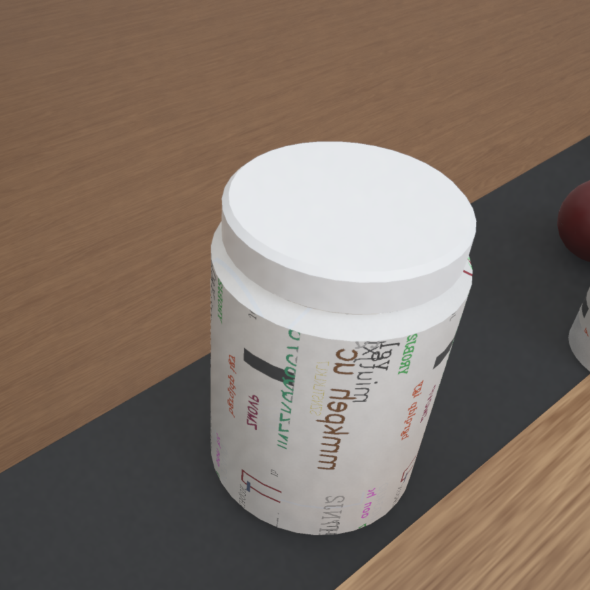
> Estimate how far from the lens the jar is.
18.6 cm.
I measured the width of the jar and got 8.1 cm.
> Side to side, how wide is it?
8.1 cm.
